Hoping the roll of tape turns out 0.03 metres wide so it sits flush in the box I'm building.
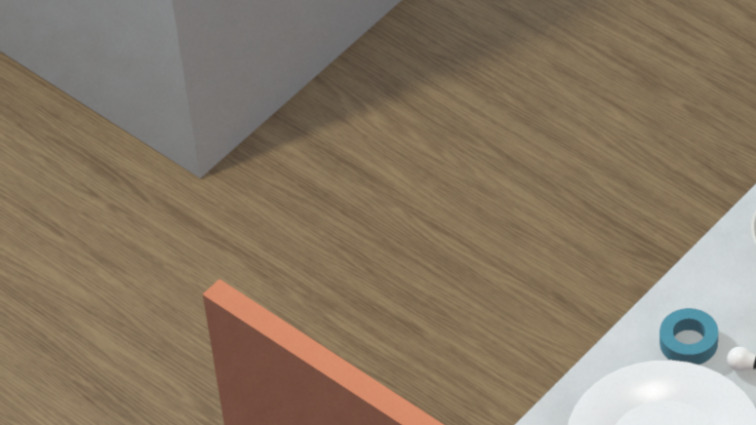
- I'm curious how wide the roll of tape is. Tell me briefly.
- For the roll of tape, the width is 0.06 metres.
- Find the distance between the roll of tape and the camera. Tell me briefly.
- The distance between the lens and the roll of tape is 3.42 metres.
